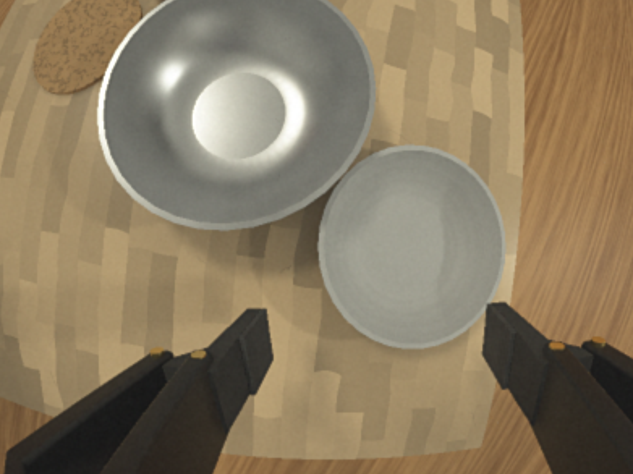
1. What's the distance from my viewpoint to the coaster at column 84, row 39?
18.4cm.
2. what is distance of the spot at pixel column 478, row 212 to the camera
20cm.
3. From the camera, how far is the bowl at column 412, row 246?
20.8cm.
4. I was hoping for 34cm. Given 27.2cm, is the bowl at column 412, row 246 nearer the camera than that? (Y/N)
Y.
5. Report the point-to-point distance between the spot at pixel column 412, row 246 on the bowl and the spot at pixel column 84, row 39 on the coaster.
26.9cm.
